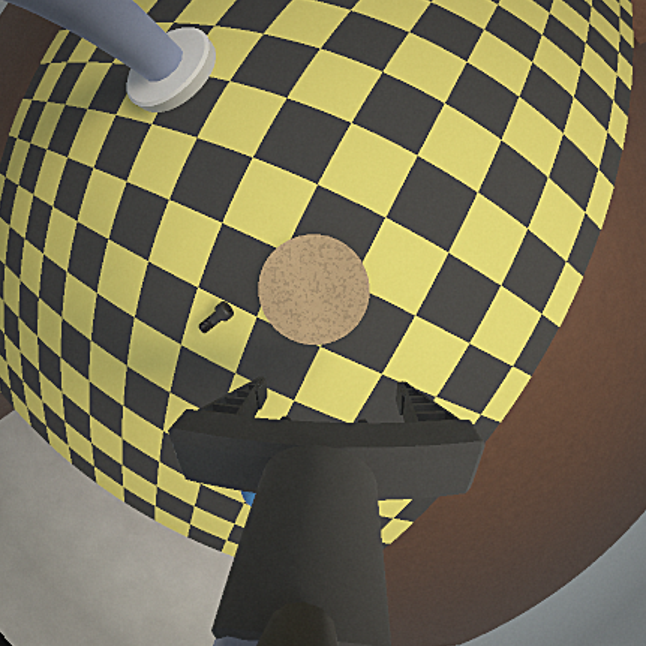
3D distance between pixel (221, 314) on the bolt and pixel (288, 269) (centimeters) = 6.5
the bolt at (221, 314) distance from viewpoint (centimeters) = 22.5
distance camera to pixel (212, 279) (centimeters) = 23.4
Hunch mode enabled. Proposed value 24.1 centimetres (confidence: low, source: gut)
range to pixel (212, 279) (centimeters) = 23.4
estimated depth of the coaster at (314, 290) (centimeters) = 22.7
